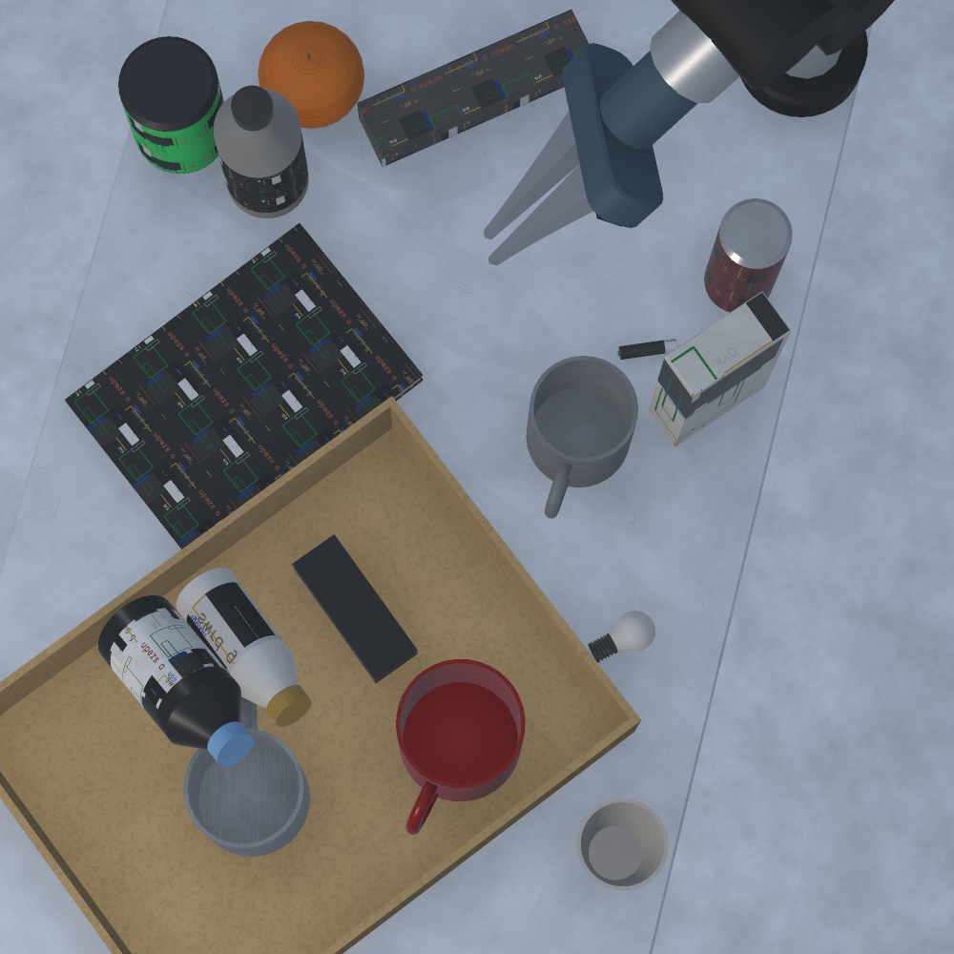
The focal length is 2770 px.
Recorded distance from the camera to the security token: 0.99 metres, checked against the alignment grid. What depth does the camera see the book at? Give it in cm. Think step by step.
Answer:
Physical size ≈ 22.5 cm
Edge pixels: (126, 478), (362, 300)
Size in the image = sqrt((362 - 126)^2 + (478 - 300)^2) = 296 px
Depth = focal length * physical size / size in the image = 2770 * 22.5 / 296 = 210.6 cm
